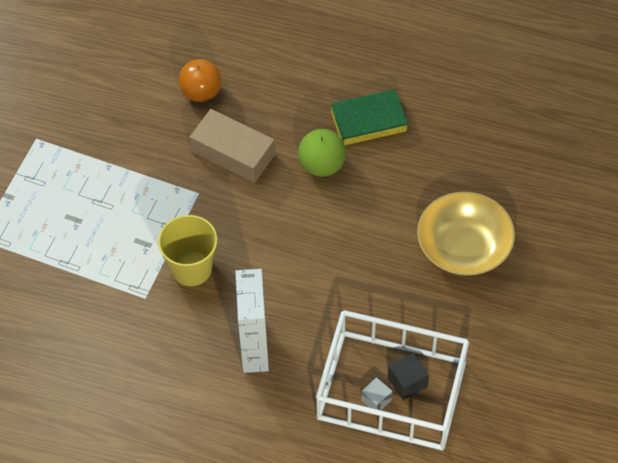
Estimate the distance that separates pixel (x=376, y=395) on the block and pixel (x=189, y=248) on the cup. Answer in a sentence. From pixel (x=376, y=395) on the block to pixel (x=189, y=248) on the cup it is 0.4 meters.
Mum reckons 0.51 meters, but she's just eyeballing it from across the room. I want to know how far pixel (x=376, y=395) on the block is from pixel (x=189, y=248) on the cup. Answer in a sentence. The Euclidean distance from pixel (x=376, y=395) on the block to pixel (x=189, y=248) on the cup measures 0.4 meters.
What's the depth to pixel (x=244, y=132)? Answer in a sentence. The z-distance from the camera to pixel (x=244, y=132) is 2.68 meters.
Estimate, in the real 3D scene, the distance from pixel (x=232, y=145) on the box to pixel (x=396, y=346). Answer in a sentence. From pixel (x=232, y=145) on the box to pixel (x=396, y=346) it is 0.43 meters.
